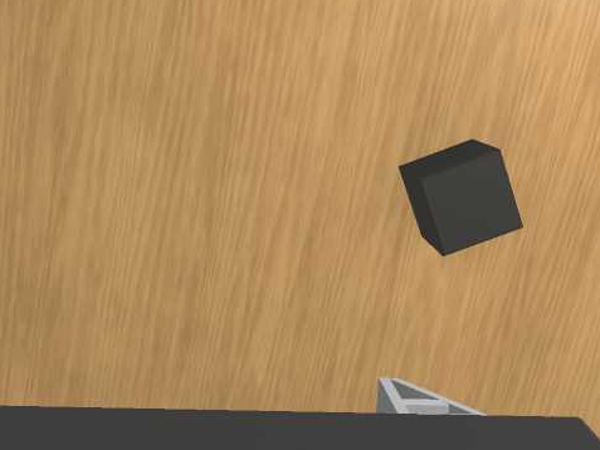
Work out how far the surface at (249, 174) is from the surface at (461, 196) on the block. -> 0.112 metres
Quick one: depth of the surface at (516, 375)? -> It's about 0.421 metres away.
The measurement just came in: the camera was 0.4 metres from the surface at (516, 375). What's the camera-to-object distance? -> 0.4 metres from the camera.
